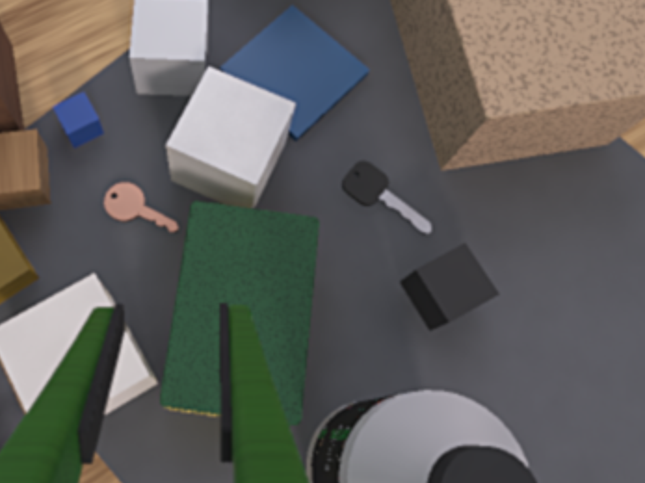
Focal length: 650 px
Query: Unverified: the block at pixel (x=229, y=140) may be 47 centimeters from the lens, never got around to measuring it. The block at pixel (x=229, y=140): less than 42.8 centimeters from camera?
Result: yep
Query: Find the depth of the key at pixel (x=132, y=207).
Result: 35.3 centimeters
